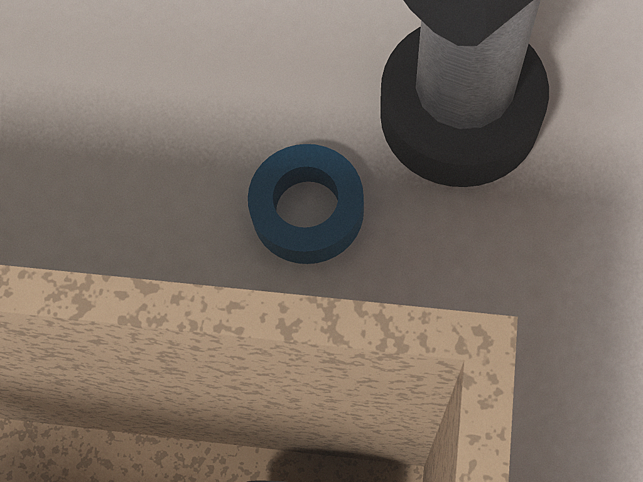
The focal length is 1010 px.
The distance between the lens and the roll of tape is 50 cm.
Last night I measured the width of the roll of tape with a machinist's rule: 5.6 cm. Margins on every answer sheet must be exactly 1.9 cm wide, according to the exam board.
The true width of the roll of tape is 5.6 cm.
